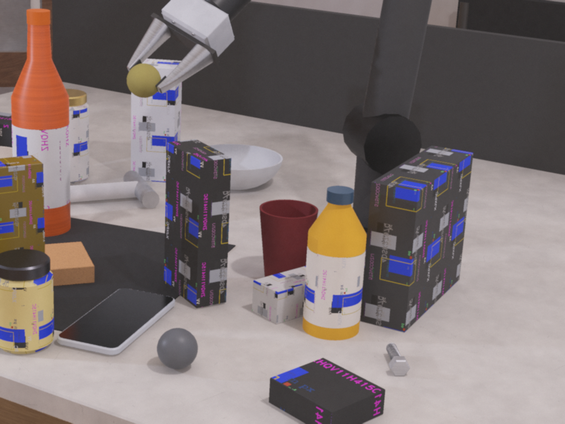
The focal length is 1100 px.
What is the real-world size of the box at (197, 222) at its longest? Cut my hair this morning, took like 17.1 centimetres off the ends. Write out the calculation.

Depth ≈ 129.4 cm
Edges: (196, 307), (198, 140)
Size in the image = sqrt((198 - 196)^2 + (307 - 140)^2) = 167 px
Actual size = depth * size in the image / focal length = 129.4 * 167 / 1100 = 19.6 cm
